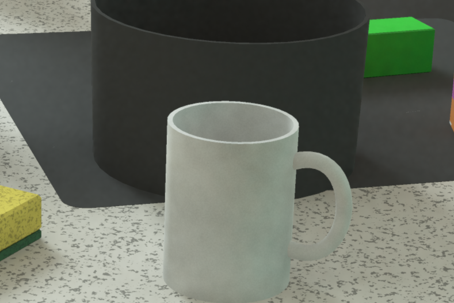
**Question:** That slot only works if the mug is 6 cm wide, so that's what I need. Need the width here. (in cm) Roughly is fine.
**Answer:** around 11 cm

